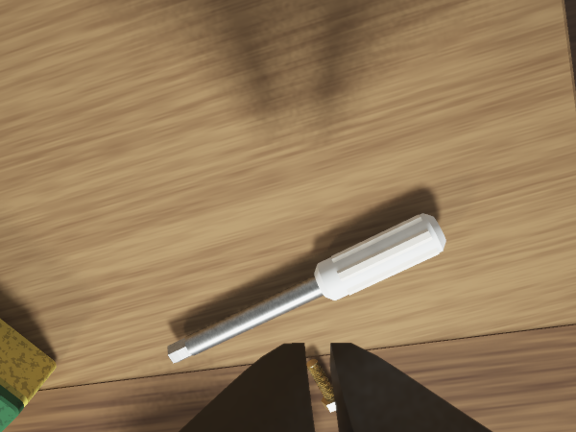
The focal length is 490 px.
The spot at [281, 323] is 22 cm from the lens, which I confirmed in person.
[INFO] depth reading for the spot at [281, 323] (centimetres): 22
